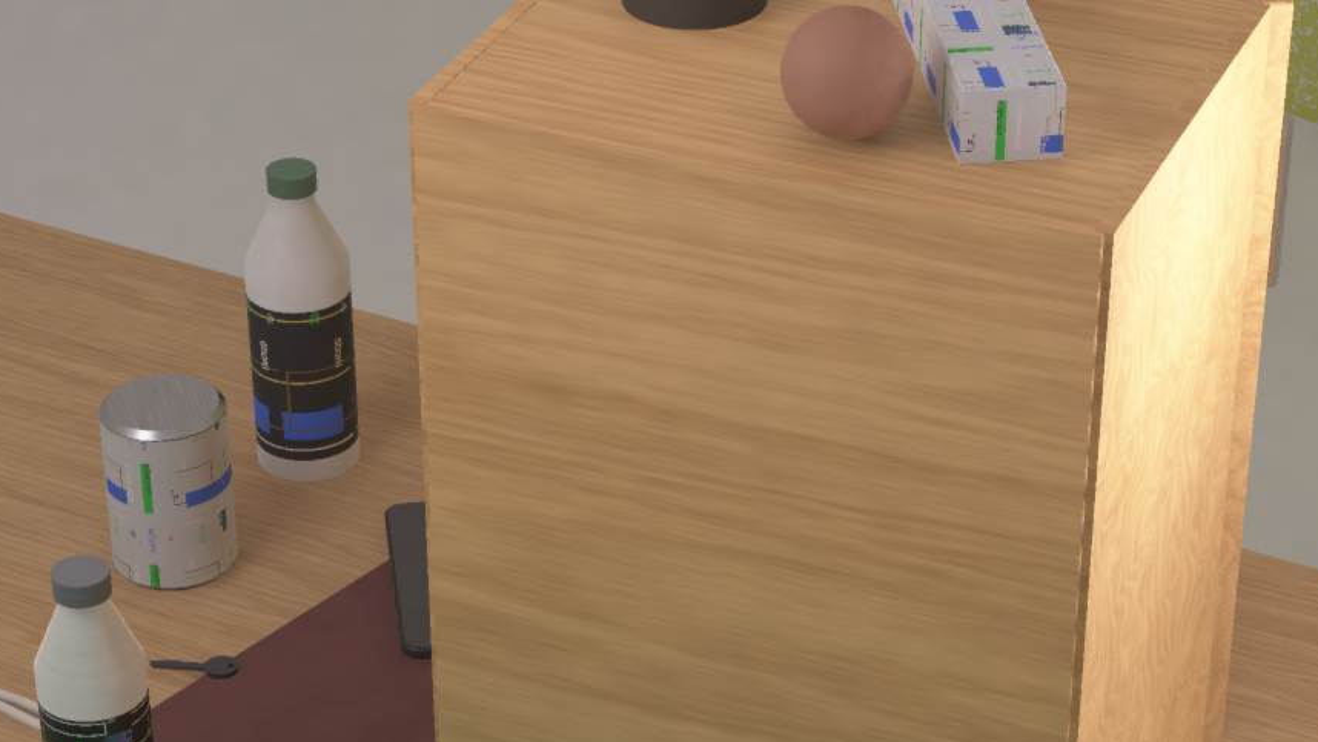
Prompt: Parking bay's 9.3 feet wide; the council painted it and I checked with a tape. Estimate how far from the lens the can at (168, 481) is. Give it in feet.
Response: Around 7 feet

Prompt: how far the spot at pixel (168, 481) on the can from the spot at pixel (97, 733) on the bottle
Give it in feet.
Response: Around 0.9 feet

